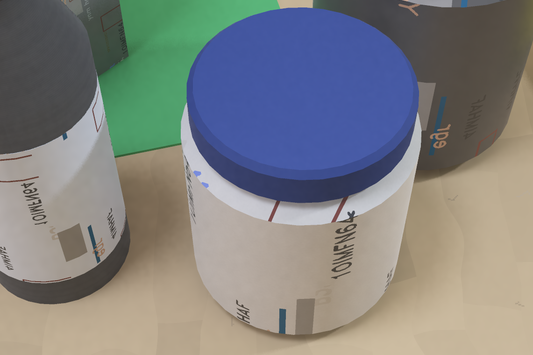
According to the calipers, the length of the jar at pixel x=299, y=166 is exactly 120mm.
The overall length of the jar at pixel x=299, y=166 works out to 120mm.
